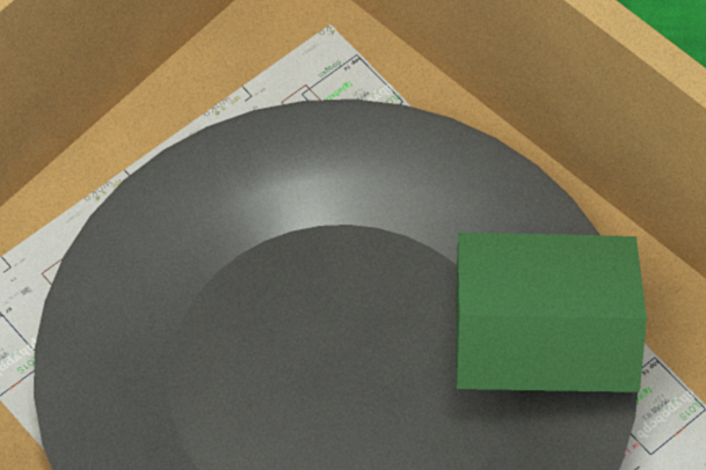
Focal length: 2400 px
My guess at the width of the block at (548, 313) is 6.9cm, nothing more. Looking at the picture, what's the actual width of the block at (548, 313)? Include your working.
Depth ≈ 88.7 cm
Edge pixels: (455, 310), (645, 313)
Size in pixels = sqrt((645 - 455)^2 + (313 - 310)^2) = 190 px
Real size = depth * size in pixels / focal length = 88.7 * 190 / 2400 = 7.0 cm
